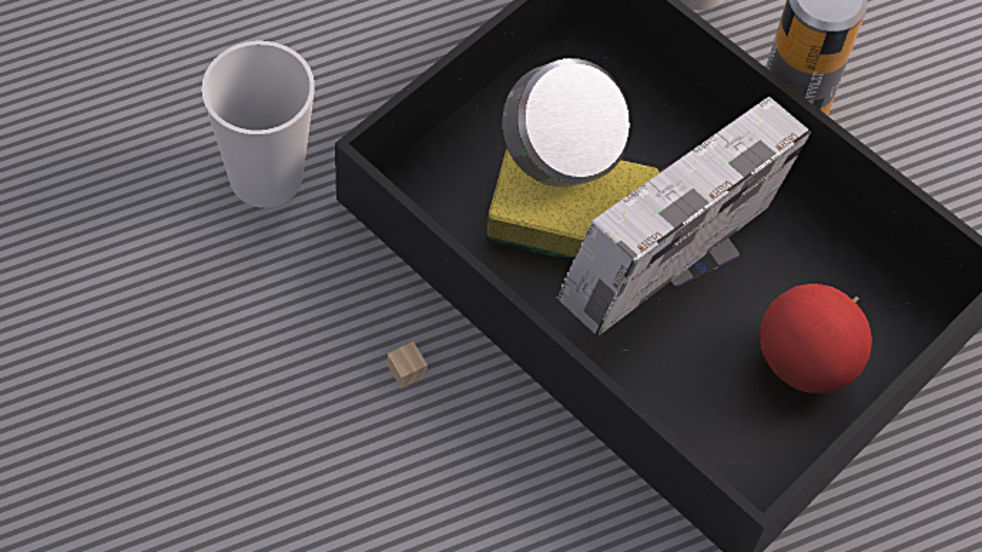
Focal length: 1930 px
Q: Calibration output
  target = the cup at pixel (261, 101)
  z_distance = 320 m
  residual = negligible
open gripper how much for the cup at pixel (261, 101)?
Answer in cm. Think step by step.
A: 320 m can't be right, so I'll go by the picture.
Distance from the camera ≈ 127.1 cm
Endpoints: (211, 124), (308, 124)
Apparent span = 308 - 211 = 97 px
Real span = distance from the camera · apparent span / focal length = 127.1 · 97 / 1930 = 6.4 cm
